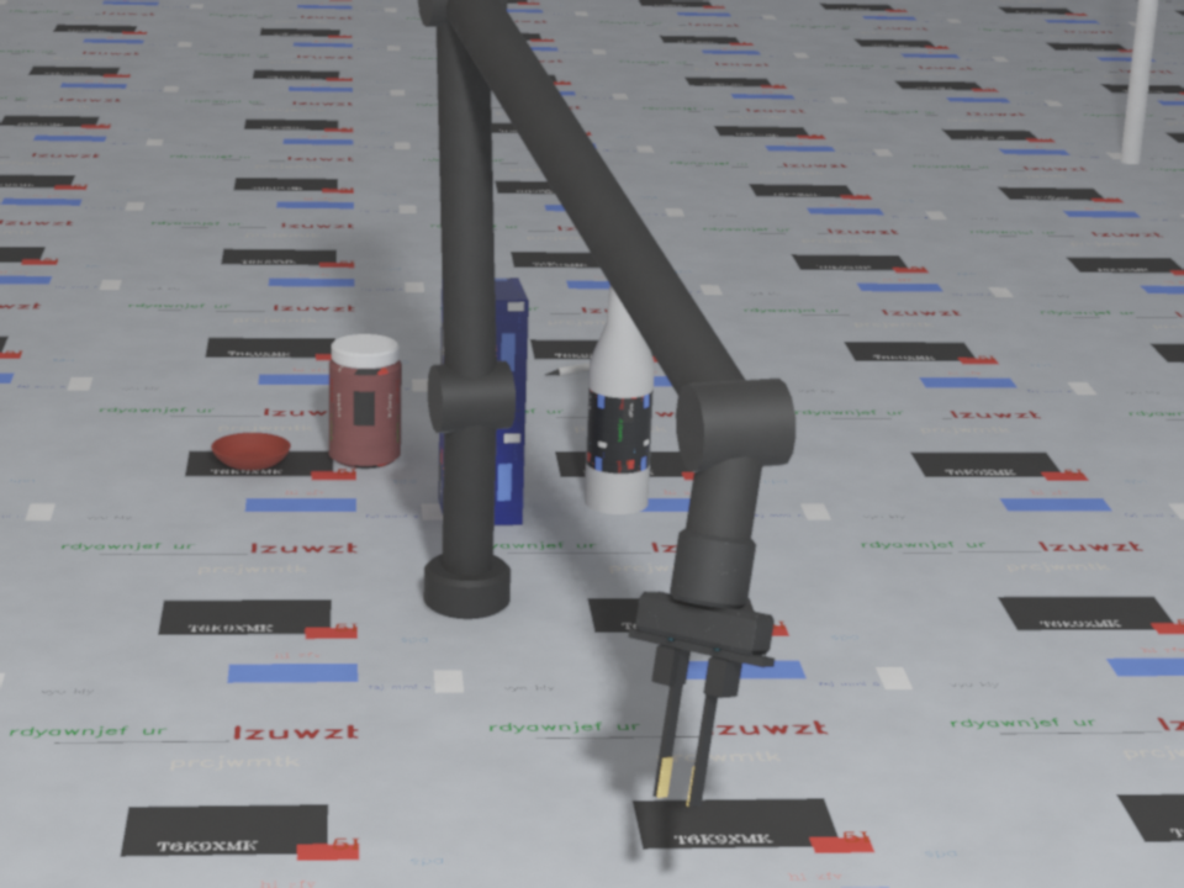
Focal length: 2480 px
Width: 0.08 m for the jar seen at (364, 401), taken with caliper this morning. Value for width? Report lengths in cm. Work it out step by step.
Actual span = 8.0 cm (your figure)
There's nothing to calculate: the width is 8.0 cm.
